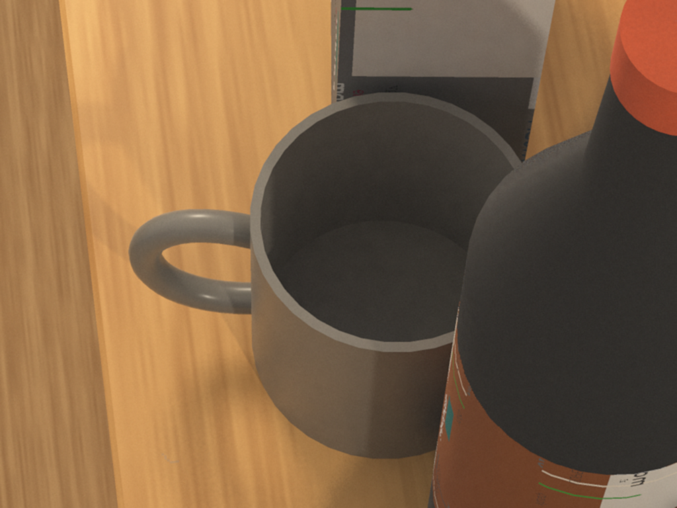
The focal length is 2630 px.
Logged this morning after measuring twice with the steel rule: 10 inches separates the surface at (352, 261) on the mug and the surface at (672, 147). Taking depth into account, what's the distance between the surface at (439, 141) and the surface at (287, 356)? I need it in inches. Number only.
2.7
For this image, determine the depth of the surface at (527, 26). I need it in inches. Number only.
25
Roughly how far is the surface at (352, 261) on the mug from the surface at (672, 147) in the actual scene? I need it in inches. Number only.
10
